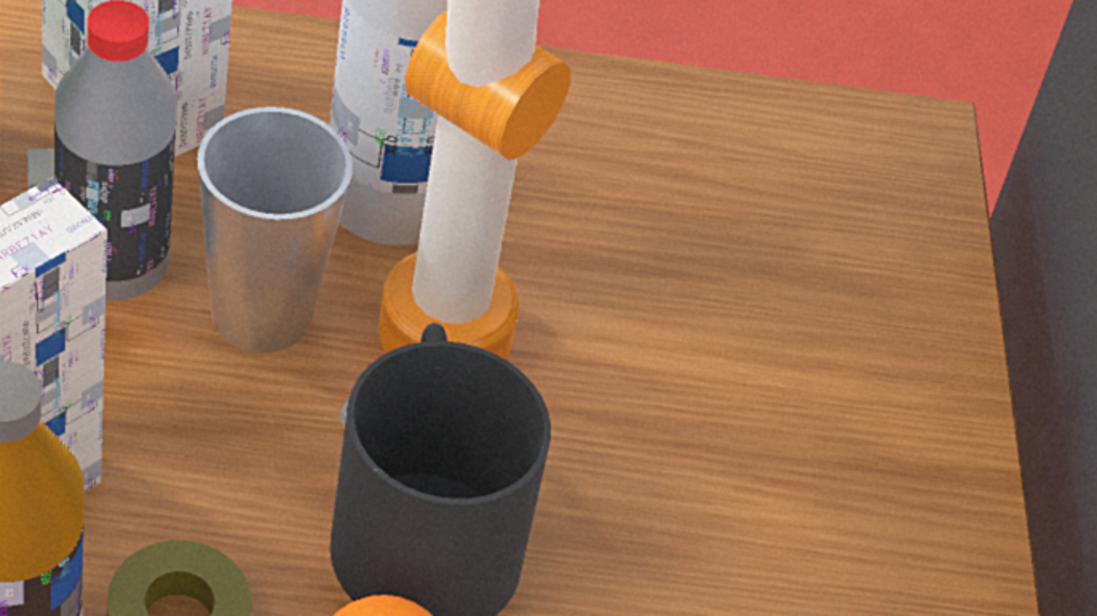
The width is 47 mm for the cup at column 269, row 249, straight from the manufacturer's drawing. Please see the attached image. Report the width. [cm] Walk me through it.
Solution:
Physical span ≈ 4.7 cm, as given
There's nothing to calculate: the width is 4.7 cm.
